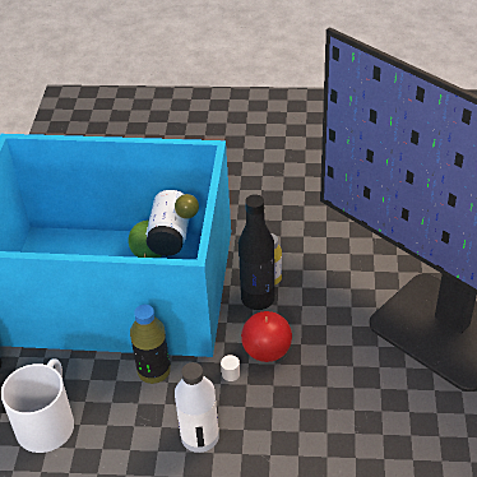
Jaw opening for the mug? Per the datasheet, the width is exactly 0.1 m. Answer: 0.1 m
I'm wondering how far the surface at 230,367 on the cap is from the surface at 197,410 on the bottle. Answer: 0.19 m
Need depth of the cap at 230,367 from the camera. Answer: 1.66 m
